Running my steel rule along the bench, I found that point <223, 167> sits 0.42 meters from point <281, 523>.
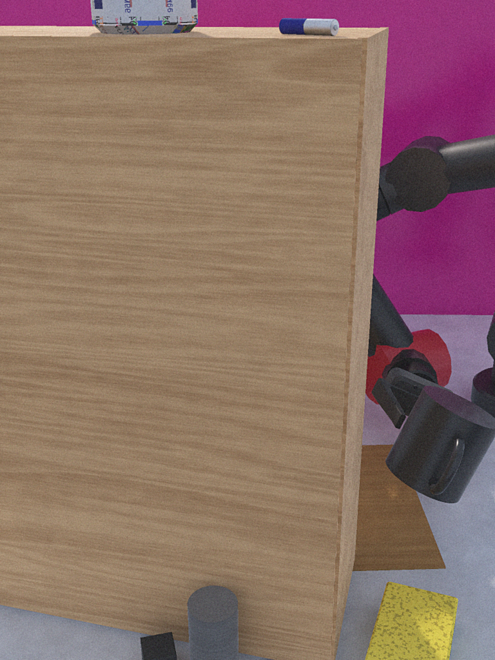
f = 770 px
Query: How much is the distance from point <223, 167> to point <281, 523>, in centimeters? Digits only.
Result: 42
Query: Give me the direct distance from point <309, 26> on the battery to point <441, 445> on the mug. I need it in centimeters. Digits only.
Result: 59.1
